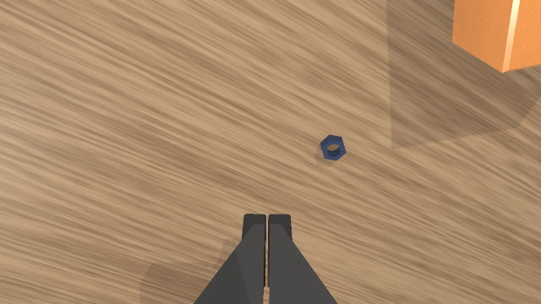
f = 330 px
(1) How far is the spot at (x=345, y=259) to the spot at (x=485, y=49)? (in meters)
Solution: 0.13 metres
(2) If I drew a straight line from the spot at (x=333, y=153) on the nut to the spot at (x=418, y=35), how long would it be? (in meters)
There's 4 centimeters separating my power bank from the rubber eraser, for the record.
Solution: 0.057 metres
